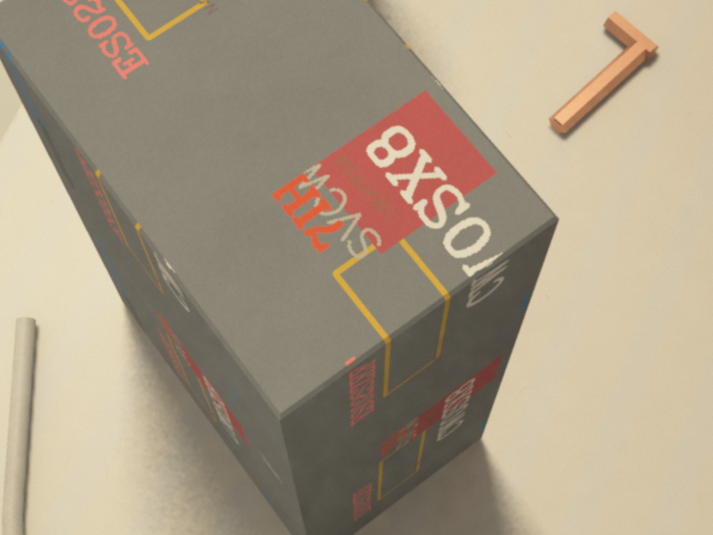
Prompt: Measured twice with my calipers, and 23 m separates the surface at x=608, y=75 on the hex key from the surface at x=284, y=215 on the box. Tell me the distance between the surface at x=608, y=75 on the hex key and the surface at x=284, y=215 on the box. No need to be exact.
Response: That 23 m doesn't fit this picture. I'd estimate 23 cm.

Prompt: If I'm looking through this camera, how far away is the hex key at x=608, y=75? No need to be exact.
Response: 45 cm

